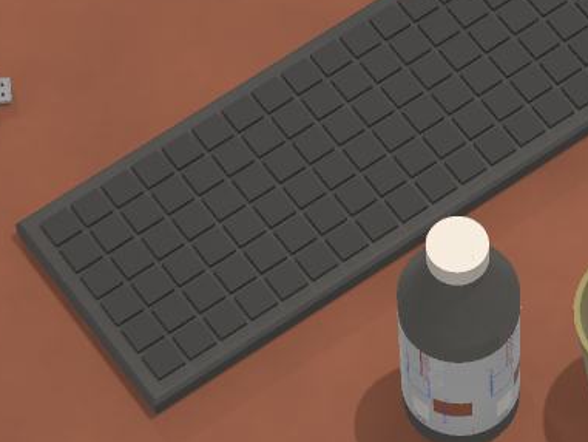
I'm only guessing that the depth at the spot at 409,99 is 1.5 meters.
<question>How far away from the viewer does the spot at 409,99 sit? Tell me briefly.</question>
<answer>The camera is separated from the spot at 409,99 by 1.97 meters.</answer>
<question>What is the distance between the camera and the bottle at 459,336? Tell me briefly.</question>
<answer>Relative to the camera, the bottle at 459,336 sits at a depth of 1.78 meters.</answer>
